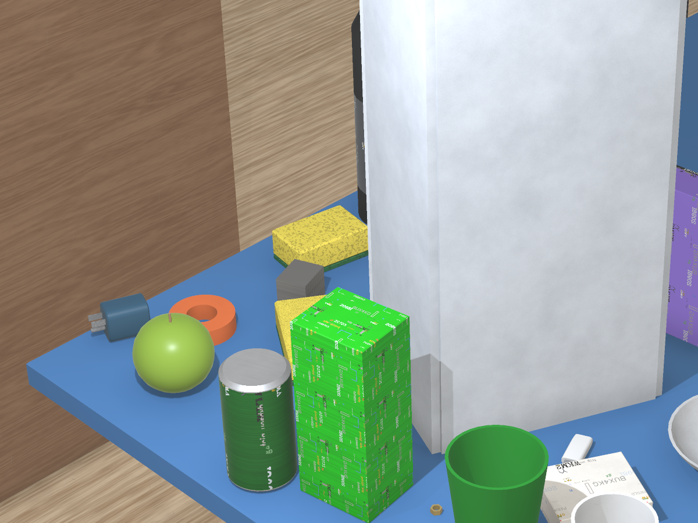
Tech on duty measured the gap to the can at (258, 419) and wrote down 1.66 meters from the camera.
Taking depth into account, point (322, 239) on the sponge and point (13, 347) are 1.07 meters apart.
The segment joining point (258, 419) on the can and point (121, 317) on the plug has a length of 0.28 meters.
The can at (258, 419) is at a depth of 1.66 meters.
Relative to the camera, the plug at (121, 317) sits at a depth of 1.89 meters.
